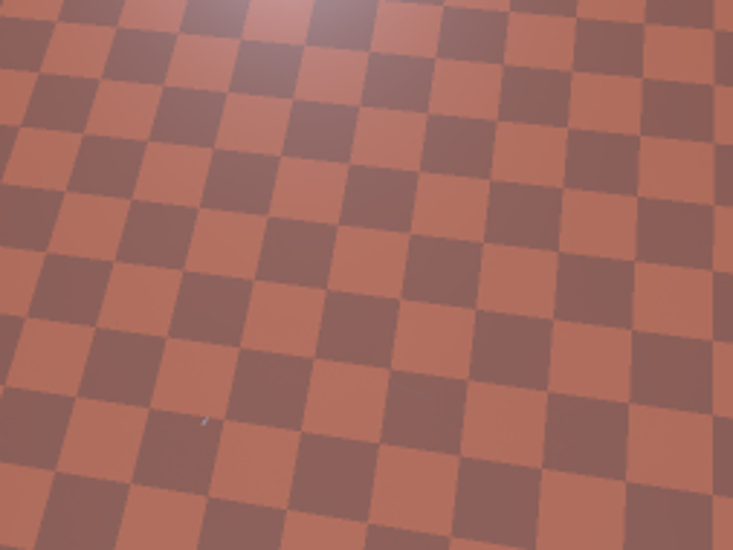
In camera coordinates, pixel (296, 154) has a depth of 21.3 cm.
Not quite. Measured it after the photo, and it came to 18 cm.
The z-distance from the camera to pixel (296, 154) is 18 cm.
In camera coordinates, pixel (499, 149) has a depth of 18 cm.
